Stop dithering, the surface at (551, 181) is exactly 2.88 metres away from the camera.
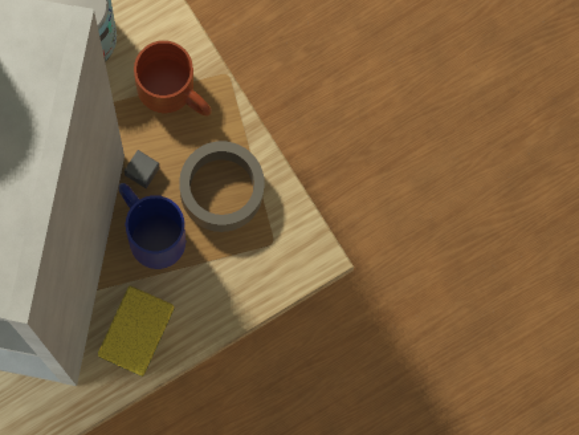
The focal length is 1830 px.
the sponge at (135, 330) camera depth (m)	2.14
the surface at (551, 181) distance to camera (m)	2.88
